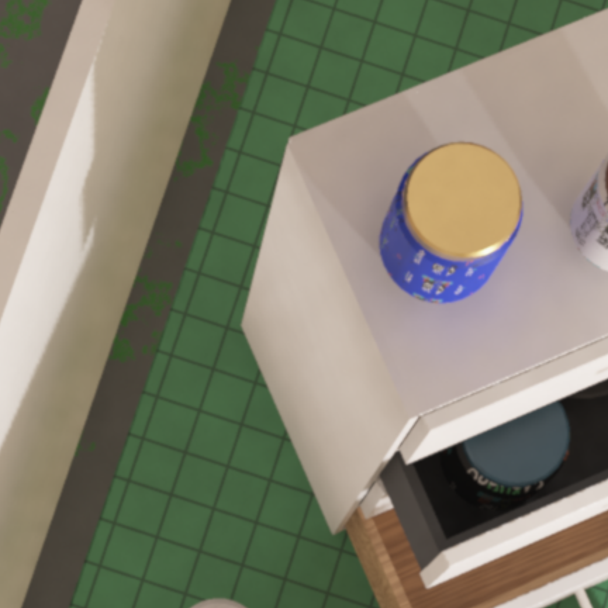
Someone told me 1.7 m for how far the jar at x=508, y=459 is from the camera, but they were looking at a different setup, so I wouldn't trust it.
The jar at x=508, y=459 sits 2 m from the camera.
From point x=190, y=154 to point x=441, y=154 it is 1.5 m.
